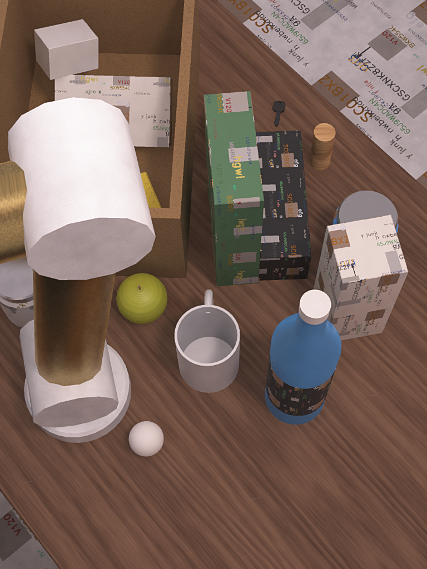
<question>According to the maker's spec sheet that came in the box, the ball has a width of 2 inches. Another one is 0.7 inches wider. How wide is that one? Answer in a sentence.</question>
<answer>Going by the figure you gave, it's 2.7 inches.</answer>
